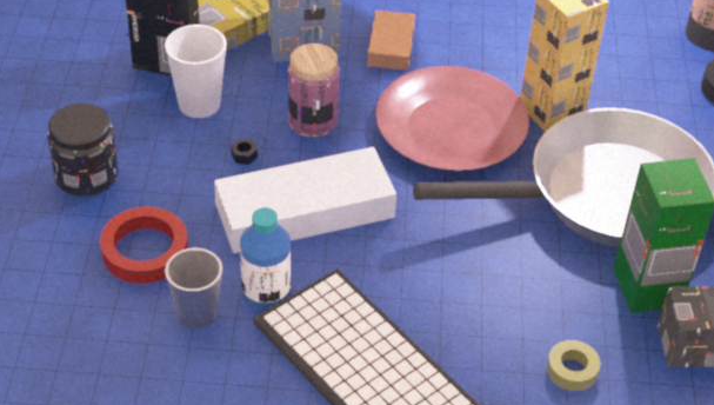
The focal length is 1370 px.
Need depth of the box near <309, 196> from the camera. It's roughly 1.74 meters from the lens.
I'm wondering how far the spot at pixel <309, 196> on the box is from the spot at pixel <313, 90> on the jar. roughly 0.16 meters
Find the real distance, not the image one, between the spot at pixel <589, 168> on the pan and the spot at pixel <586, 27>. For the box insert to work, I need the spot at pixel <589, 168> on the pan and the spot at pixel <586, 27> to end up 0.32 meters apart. About 0.19 meters.
